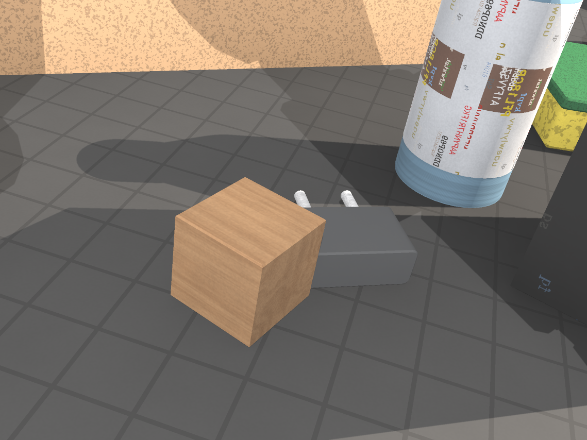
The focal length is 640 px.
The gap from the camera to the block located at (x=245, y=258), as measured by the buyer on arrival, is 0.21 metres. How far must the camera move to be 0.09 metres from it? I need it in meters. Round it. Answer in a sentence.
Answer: Going by the figure you gave, it's 0.12 metres.
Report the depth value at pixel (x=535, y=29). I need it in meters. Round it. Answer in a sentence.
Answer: The camera is separated from pixel (x=535, y=29) by 0.28 metres.
